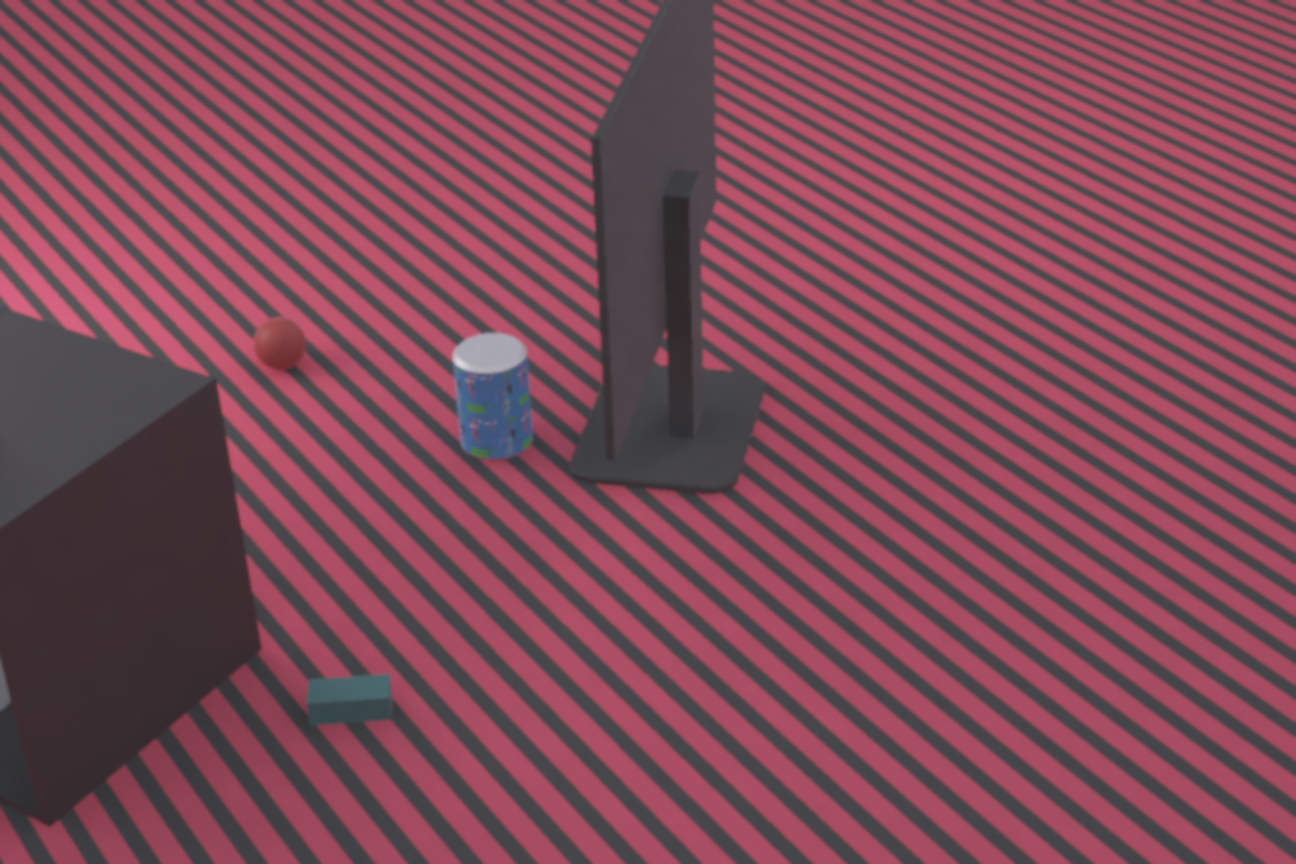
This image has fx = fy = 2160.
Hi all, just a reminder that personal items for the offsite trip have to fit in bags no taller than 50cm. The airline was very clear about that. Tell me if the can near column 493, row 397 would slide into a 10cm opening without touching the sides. yes
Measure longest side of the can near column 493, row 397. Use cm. My estimate is 12cm.
